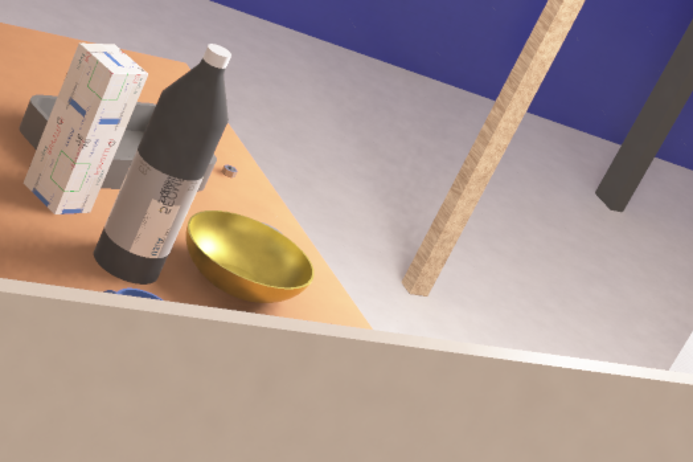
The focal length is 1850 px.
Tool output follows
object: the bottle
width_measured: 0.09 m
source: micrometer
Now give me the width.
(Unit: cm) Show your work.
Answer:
Real size = 9.0 cm (as stated)
There's nothing to calculate: the width is 9.0 cm.
